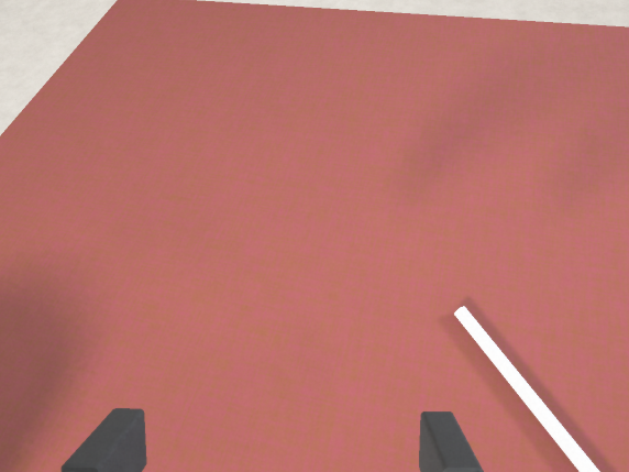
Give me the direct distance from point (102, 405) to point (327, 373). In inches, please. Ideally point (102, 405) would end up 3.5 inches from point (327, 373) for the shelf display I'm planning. Around 4.3 inches.
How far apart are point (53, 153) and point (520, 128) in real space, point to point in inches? Around 12.5 inches.
